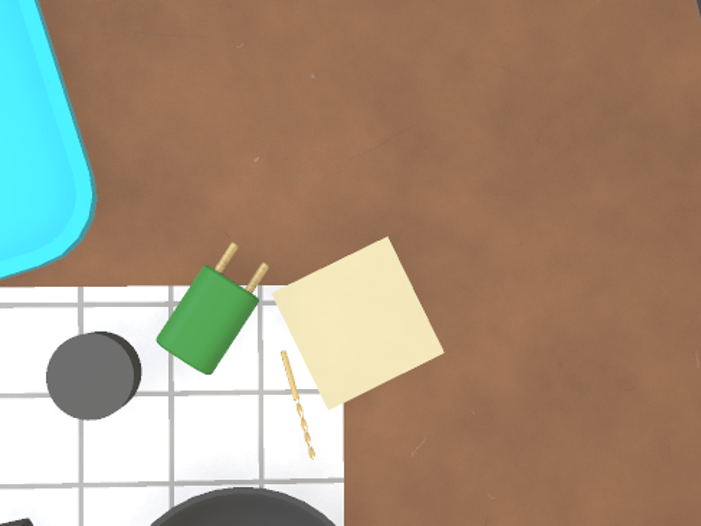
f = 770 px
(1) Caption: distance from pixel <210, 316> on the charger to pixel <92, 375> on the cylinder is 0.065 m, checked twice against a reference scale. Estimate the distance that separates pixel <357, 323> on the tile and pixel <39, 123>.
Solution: 0.197 m
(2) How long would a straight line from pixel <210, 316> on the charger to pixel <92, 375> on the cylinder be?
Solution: 0.065 m
